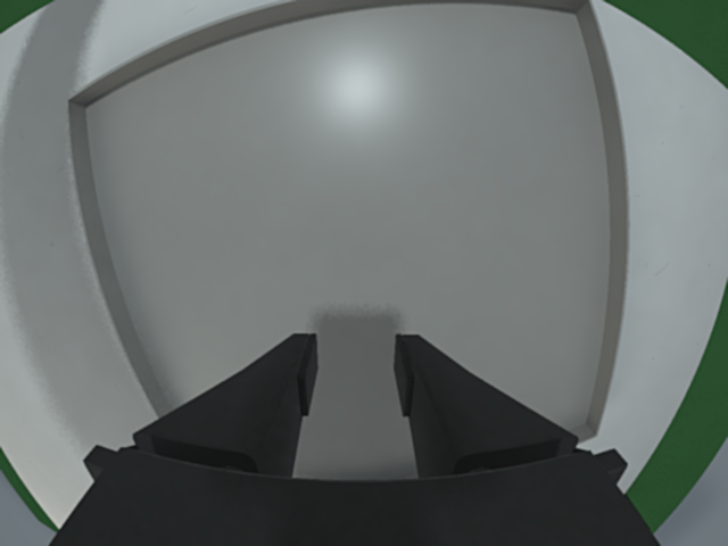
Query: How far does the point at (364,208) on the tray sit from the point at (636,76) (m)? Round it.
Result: Around 0.21 m, point to point.
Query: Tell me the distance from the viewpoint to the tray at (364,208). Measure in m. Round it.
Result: Maybe 0.16 m.
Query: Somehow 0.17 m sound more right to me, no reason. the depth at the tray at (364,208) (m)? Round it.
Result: 0.16 m.
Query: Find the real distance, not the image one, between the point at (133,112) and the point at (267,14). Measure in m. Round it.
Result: Just about 0.1 m.
